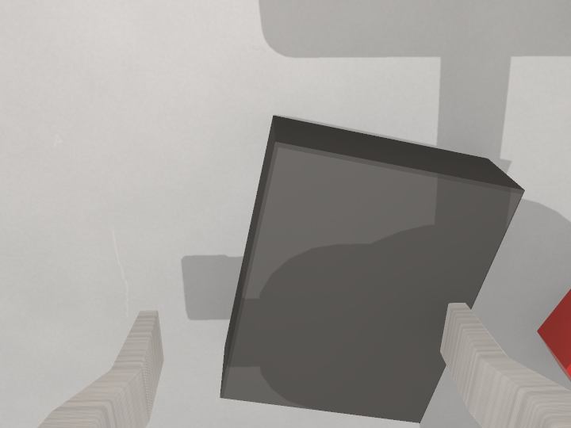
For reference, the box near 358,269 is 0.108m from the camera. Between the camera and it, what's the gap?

Depth: 0.108m.

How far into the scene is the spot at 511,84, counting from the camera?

That's 0.113m.

